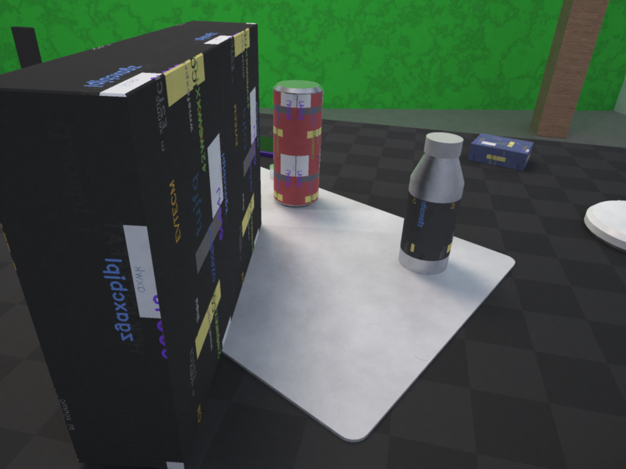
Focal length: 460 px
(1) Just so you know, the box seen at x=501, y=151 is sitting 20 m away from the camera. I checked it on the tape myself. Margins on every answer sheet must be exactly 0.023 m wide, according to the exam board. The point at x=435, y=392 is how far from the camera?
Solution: 0.303 m.
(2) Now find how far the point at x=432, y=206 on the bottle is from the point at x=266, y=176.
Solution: My estimate is 0.284 m.
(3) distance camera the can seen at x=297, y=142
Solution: 0.492 m, roughly.
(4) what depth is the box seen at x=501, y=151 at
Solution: That 20 m doesn't fit this picture. I'd estimate 0.678 m.
